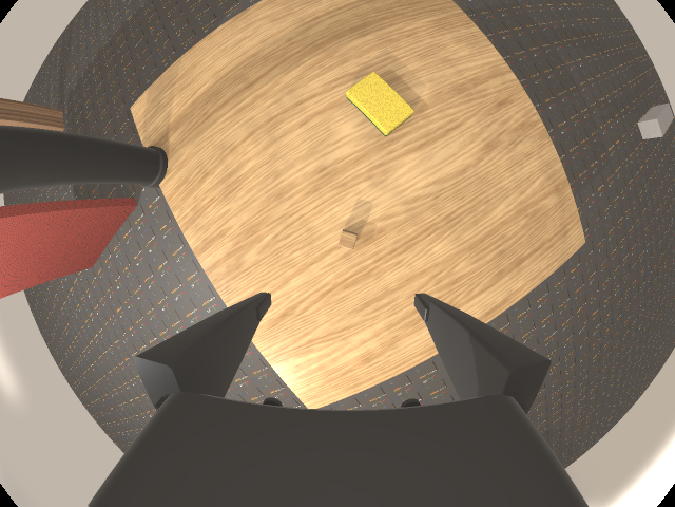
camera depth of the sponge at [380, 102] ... 36.2 cm
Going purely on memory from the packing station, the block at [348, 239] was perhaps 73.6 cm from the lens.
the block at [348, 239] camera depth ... 40.6 cm
